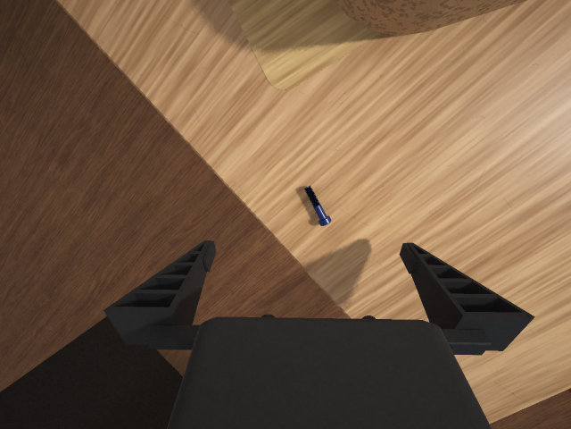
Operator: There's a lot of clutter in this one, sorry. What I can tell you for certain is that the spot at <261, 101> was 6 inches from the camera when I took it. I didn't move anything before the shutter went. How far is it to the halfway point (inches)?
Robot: 3 inches.
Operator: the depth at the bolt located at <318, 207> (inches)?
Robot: Roughly 6.1 inches.
